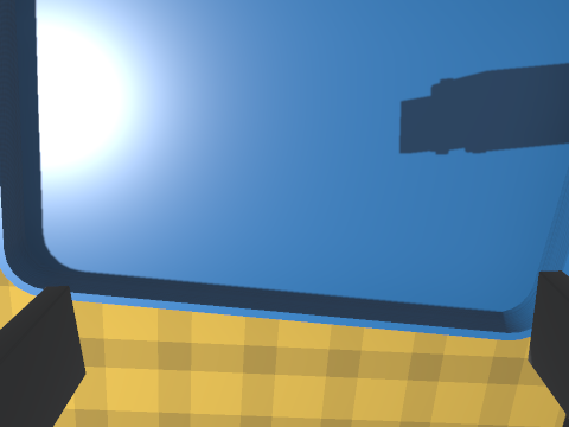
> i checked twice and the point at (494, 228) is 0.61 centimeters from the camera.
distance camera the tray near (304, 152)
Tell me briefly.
Depth: 29.1 centimeters.
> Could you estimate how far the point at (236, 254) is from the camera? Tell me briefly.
31 centimeters or so.
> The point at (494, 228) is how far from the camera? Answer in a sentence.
Roughly 30.6 centimeters. The 0.61 centimeters figure must have the wrong number or unit.
